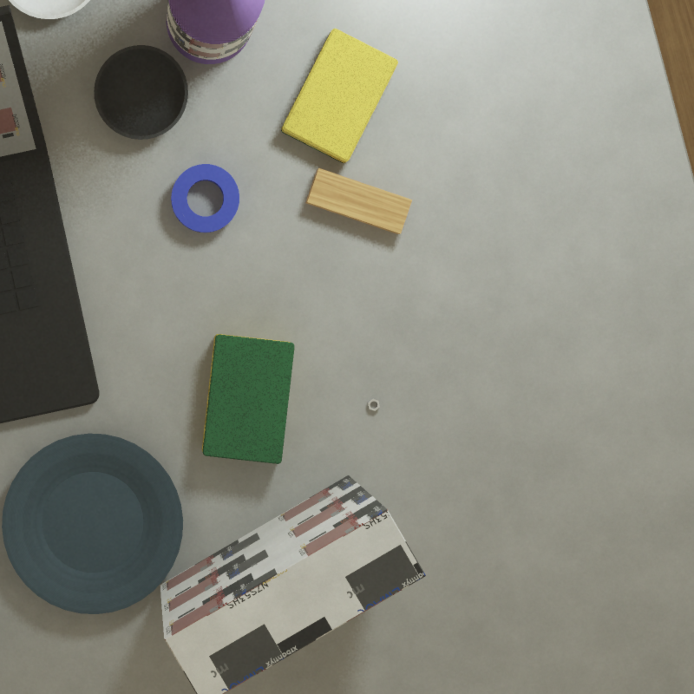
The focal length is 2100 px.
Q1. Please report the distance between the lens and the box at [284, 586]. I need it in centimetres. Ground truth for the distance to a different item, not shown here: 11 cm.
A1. 155 cm.

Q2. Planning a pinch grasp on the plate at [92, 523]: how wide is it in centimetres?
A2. 16 cm.

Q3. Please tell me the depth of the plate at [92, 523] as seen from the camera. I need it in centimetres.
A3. 184 cm.

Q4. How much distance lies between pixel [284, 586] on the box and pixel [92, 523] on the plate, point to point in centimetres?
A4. 32 cm.

